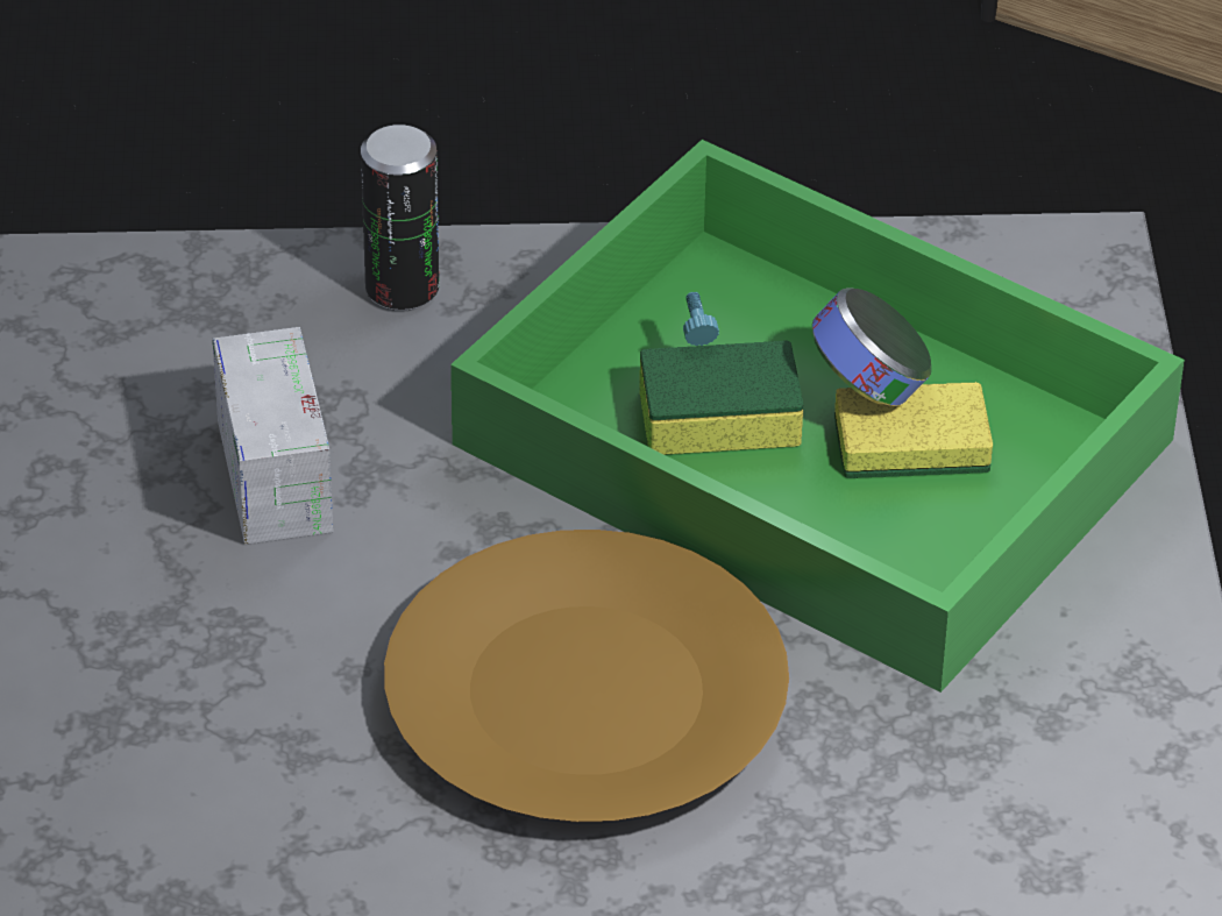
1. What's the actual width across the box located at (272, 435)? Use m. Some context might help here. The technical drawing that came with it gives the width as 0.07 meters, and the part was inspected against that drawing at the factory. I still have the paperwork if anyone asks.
0.07
